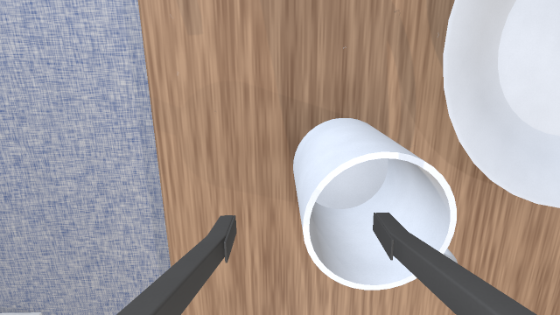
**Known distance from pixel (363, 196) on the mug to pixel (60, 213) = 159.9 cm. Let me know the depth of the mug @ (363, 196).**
About 28.8 cm.

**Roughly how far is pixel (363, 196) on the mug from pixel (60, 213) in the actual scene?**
159.9 cm.

